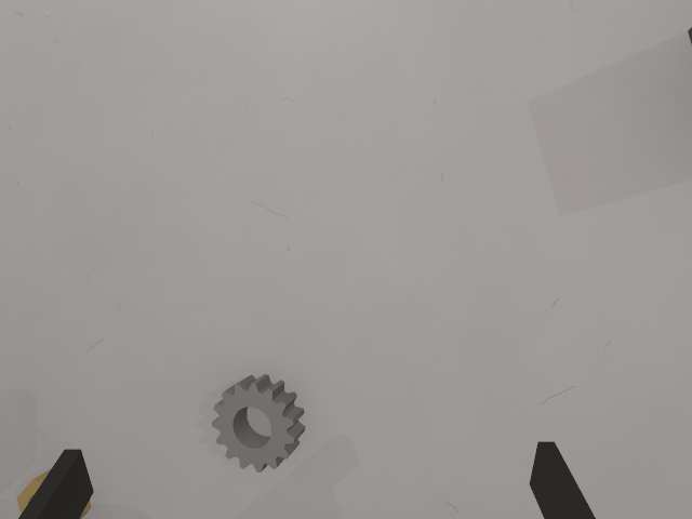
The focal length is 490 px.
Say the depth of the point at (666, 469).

154 mm.

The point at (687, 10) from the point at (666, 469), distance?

139 mm.

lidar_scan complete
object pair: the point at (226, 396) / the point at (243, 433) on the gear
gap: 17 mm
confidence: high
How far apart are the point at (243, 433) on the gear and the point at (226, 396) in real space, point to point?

17 mm.

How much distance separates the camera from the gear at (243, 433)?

186 mm.

